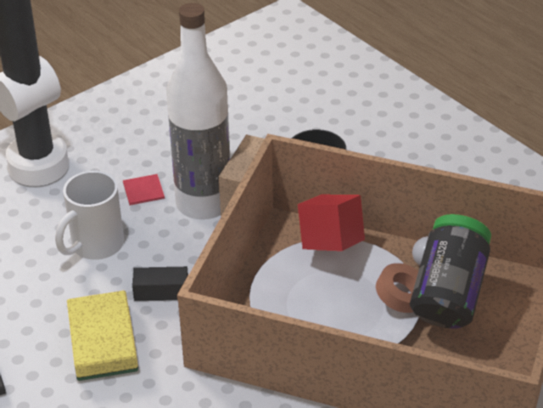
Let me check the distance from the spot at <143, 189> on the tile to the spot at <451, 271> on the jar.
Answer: about 0.47m
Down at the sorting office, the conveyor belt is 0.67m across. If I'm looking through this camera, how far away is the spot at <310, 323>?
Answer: about 1.38m
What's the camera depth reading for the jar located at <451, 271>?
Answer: about 1.46m
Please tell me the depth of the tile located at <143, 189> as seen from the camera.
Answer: about 1.72m
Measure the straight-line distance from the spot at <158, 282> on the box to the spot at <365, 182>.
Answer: about 0.29m
